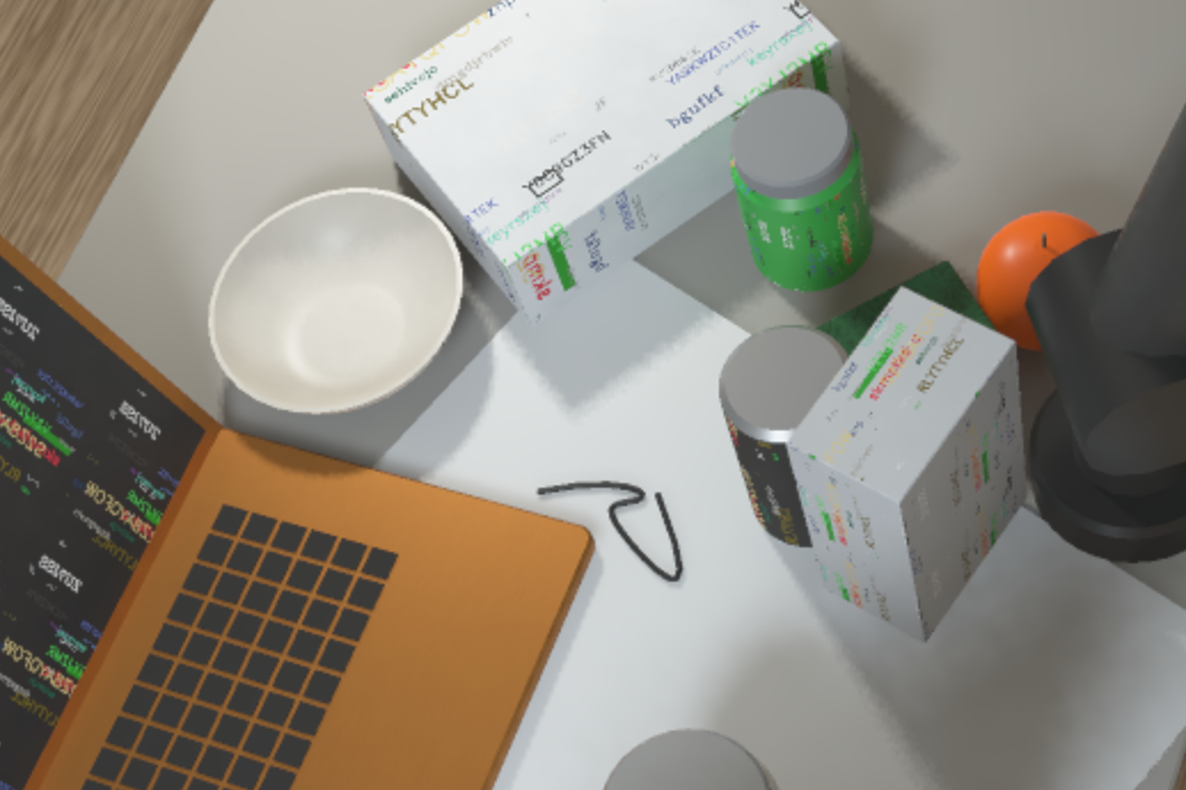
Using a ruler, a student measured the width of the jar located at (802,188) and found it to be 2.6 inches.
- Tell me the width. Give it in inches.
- 2.6 inches
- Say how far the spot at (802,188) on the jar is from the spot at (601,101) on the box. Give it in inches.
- about 6 inches
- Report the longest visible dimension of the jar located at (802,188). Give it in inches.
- about 4.4 inches
